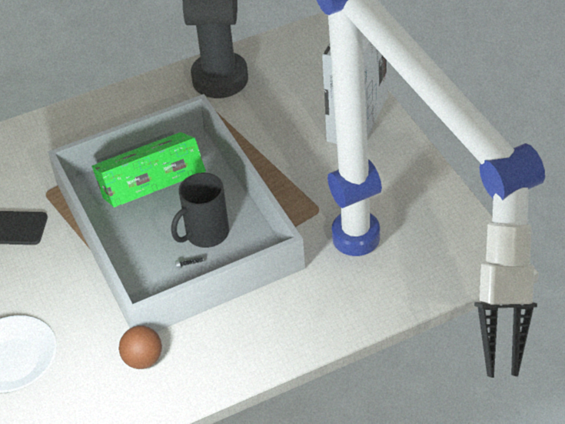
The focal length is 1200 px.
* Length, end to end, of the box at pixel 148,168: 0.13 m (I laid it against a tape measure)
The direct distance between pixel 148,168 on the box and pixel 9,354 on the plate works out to 0.28 m.
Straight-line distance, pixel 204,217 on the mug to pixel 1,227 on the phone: 0.27 m.
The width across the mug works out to 0.06 m.
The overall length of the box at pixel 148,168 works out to 0.13 m.
